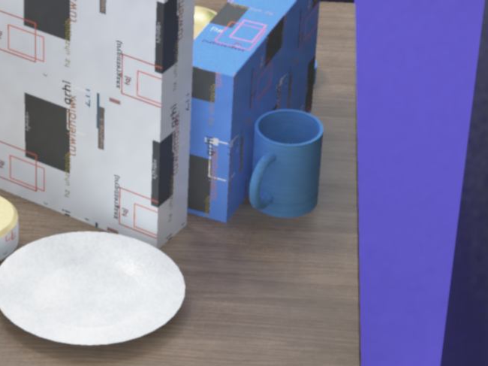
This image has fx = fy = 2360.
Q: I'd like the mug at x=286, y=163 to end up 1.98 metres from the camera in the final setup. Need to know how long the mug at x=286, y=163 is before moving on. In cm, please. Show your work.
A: Distance ≈ 228.8 cm
Edge pixels: (281, 216), (290, 110)
Apparent size = √((290 − 281)² + (216 − 110)²) = 106 px
Real size = distance × apparent size / focal length = 228.8 × 106 / 2360 = 10.3 cm
